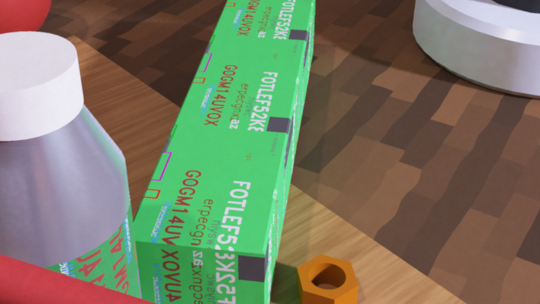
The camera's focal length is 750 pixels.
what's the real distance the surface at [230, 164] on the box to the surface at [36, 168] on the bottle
Approx. 10.2 centimetres

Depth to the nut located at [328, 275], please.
Approx. 27 centimetres

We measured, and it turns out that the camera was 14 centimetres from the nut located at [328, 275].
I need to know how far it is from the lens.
14 centimetres

